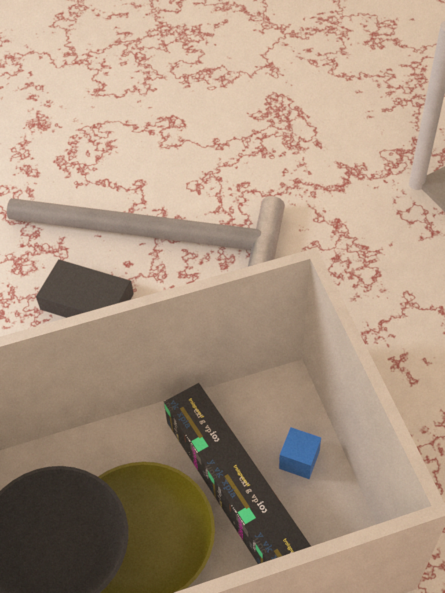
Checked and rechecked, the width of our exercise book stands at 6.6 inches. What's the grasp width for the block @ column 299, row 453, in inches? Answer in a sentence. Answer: In reality, the block @ column 299, row 453 is 1.3 inches wide.
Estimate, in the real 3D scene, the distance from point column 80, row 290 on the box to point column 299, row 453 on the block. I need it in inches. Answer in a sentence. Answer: Point column 80, row 290 on the box and point column 299, row 453 on the block are 11.6 inches apart.
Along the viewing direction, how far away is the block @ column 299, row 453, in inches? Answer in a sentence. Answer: The block @ column 299, row 453 has a depth from the camera of 33 inches.
